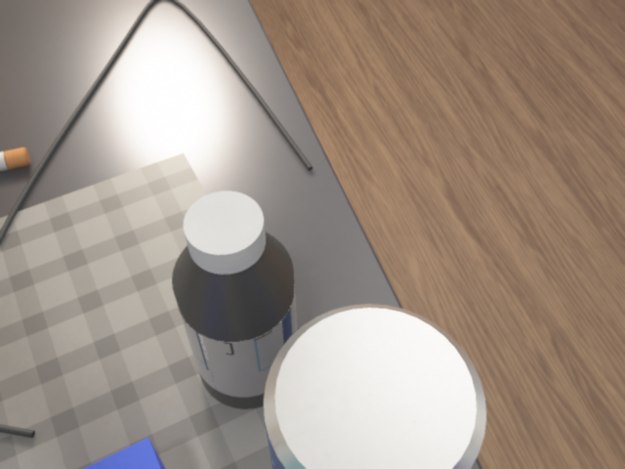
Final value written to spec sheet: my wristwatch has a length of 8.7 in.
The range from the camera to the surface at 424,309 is 44.1 in.
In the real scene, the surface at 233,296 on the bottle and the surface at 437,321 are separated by 34.4 in, point to point.
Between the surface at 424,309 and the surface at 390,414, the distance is 35.8 in.
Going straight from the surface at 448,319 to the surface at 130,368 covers 32.1 in.
